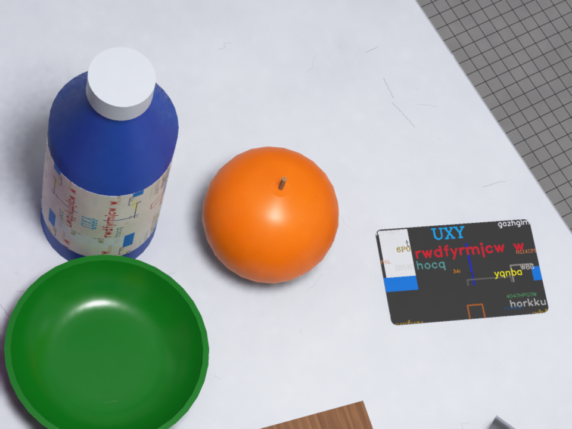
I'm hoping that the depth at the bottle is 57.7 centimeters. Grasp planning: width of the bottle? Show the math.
Distance from the camera ≈ 82.7 cm
Opposite edges: (46, 149), (172, 161)
Apparent size = √((172 - 46)² + (161 - 149)²) = 127 px
Focal length ≈ 1780 px
Real size = distance from the camera × apparent size / focal length = 82.7 × 127 / 1780 = 5.9 cm
